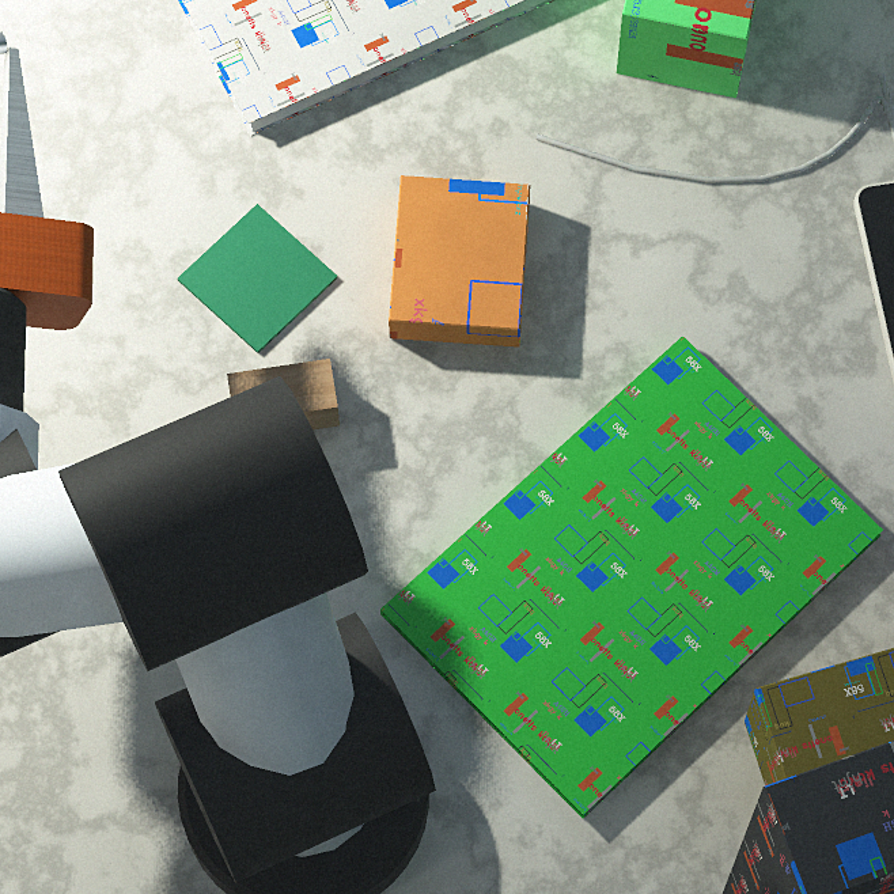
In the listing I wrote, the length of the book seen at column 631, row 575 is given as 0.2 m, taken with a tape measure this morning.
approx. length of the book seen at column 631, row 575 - 0.2 m
